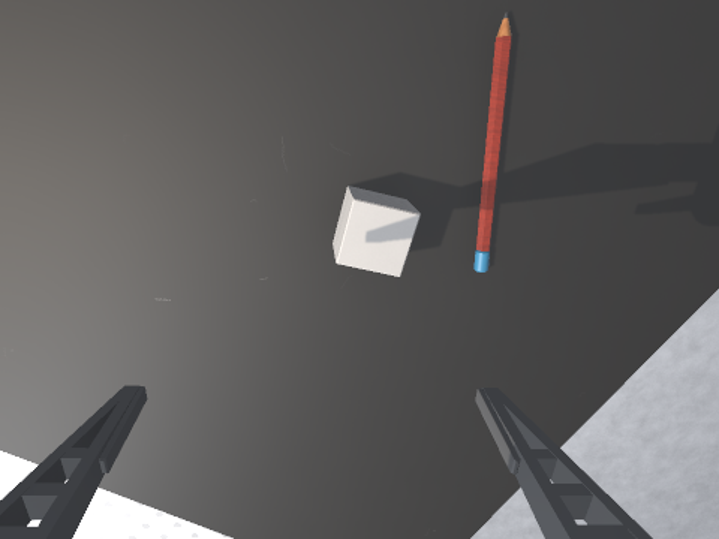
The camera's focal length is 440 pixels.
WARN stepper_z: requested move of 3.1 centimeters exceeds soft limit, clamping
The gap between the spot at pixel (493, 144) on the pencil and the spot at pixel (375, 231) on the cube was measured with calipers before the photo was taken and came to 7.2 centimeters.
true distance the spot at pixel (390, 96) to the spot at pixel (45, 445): 28.5 centimeters
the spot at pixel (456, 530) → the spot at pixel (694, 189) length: 26.1 centimeters
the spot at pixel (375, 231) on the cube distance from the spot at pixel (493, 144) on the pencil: 7.2 centimeters
